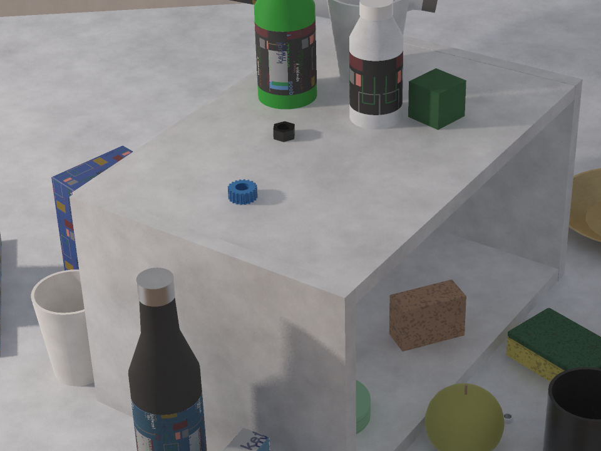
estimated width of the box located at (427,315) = 75 mm
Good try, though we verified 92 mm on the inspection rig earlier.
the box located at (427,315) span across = 92 mm
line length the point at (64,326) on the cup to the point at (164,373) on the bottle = 262 mm
